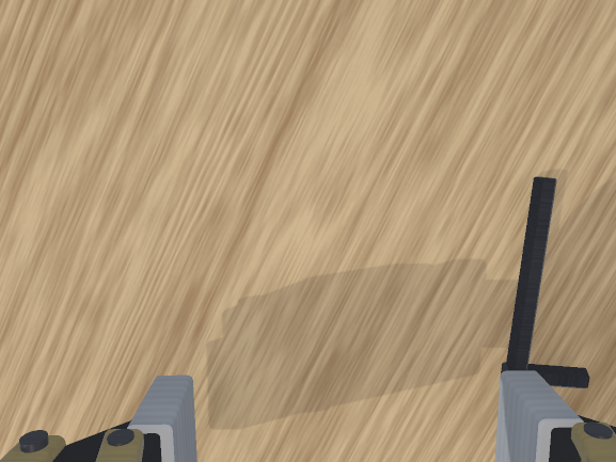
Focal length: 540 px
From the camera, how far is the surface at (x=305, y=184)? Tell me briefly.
Relative to the camera, the surface at (x=305, y=184) sits at a depth of 0.124m.
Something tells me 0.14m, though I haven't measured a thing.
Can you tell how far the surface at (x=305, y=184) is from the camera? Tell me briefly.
The distance from the camera to the surface at (x=305, y=184) is 0.124m.
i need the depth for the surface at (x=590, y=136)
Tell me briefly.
Relative to the camera, the surface at (x=590, y=136) sits at a depth of 0.122m.
